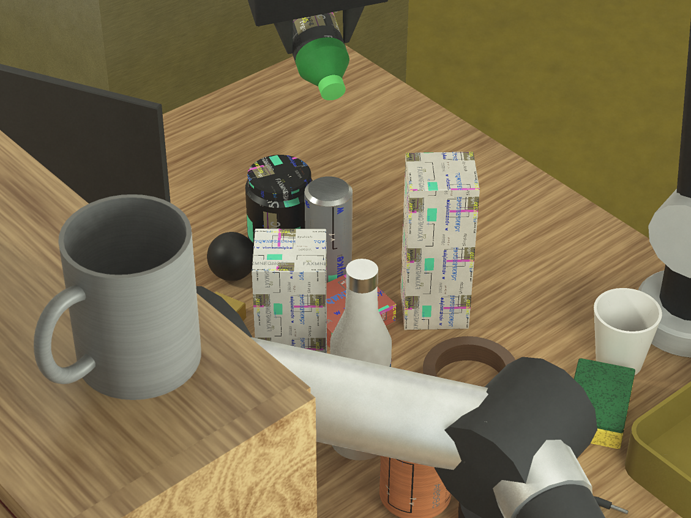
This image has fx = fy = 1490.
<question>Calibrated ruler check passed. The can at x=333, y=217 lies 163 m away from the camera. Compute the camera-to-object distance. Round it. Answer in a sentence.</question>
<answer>Roughly 163 centimetres. The 163 m figure must have the wrong number or unit.</answer>
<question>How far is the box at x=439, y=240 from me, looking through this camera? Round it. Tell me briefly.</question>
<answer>Roughly 158 centimetres.</answer>
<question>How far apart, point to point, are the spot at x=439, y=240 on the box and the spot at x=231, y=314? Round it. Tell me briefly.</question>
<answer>Around 41 centimetres.</answer>
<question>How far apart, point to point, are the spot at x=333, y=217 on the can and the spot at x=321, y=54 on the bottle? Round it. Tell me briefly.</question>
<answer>My estimate is 23 centimetres.</answer>
